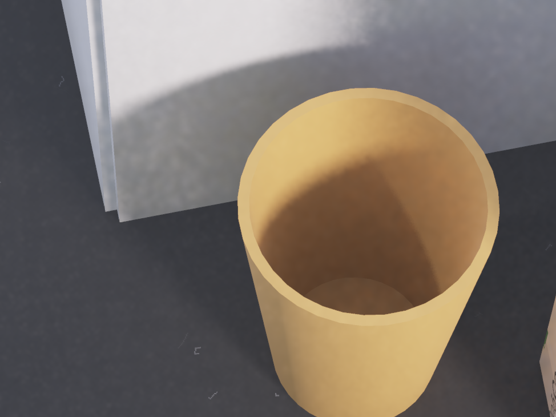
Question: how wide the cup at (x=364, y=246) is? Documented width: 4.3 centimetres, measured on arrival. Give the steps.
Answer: True span = 4.3 cm (given)
There's nothing to calculate: the width is 4.3 cm.
